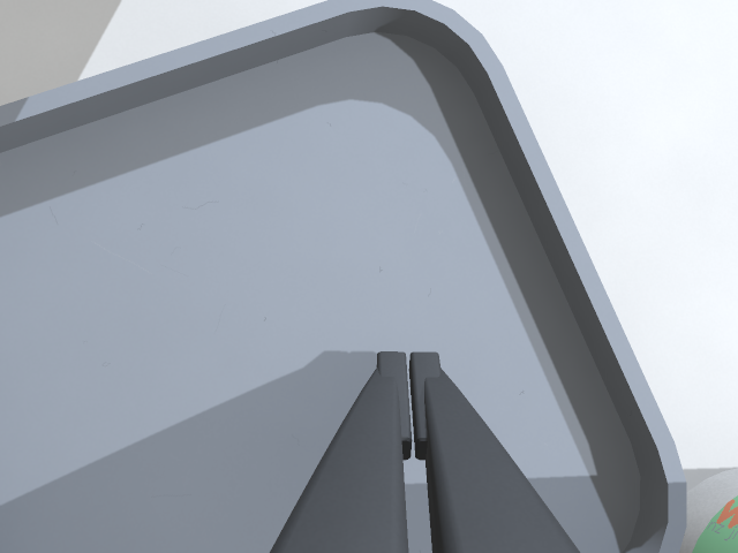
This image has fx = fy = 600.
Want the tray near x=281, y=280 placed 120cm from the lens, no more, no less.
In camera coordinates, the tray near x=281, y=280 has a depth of 15.8cm.
